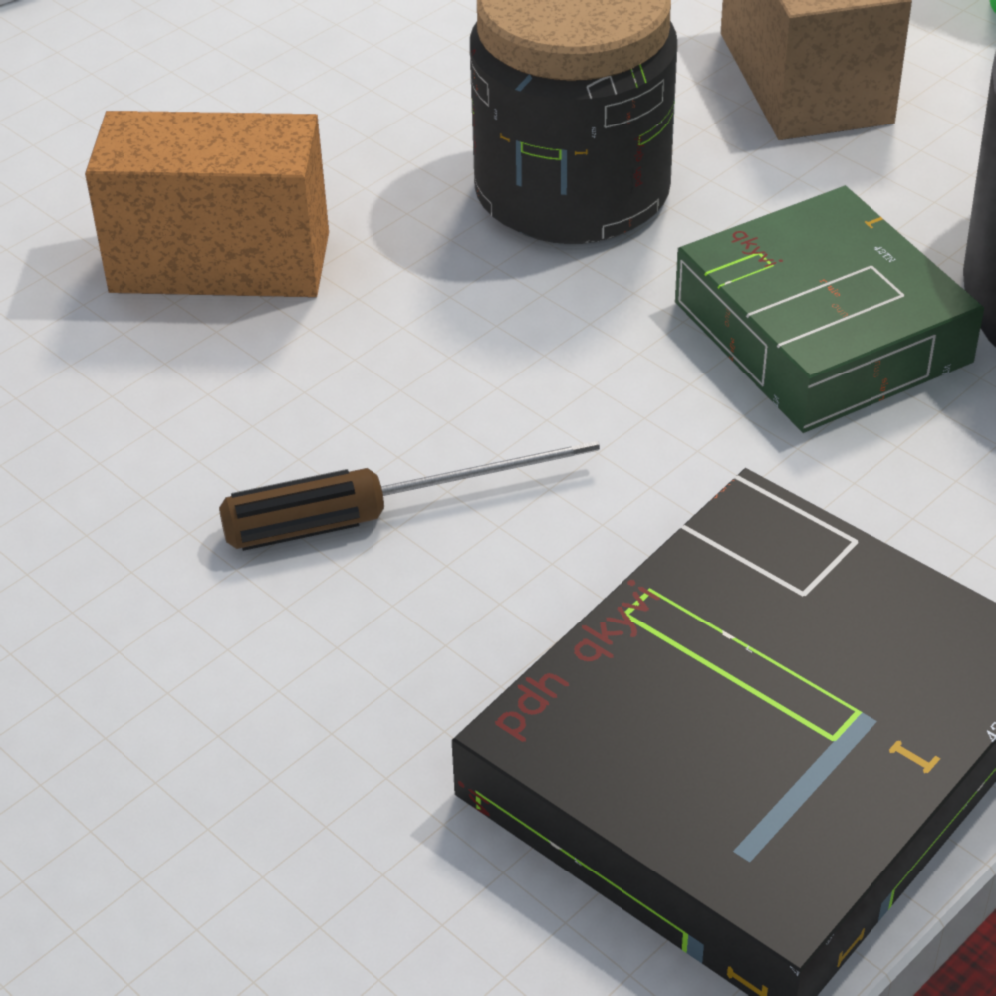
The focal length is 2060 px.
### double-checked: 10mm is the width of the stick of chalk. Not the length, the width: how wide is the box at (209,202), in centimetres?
9.3 cm

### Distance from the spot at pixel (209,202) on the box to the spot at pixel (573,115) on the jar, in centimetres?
14.4 cm

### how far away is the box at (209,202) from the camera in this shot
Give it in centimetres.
79 cm

